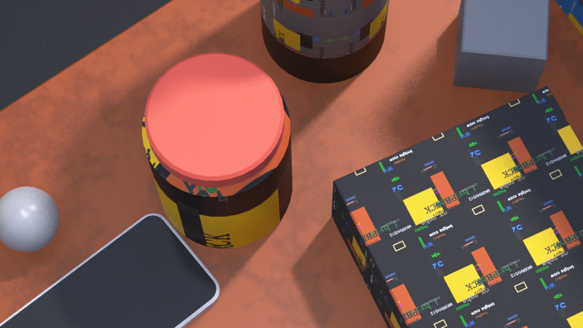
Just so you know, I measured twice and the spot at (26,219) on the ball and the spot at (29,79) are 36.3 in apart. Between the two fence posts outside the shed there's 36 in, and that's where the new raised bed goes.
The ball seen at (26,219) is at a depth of 38.9 in.
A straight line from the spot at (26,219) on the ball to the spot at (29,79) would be 36.3 in long.
